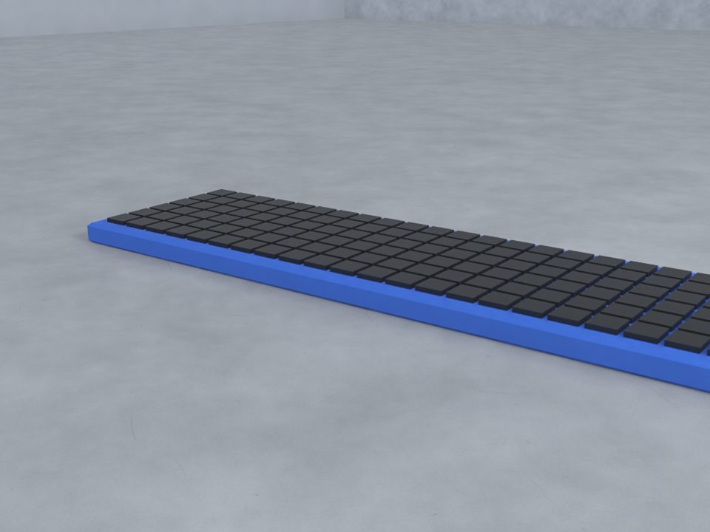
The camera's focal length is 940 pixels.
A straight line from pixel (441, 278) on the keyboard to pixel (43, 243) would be 290 millimeters long.
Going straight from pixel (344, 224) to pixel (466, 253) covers 100 millimeters.
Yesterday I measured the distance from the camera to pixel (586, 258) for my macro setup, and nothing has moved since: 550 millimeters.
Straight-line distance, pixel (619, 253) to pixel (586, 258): 81 millimeters.
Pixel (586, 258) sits 550 millimeters from the camera.
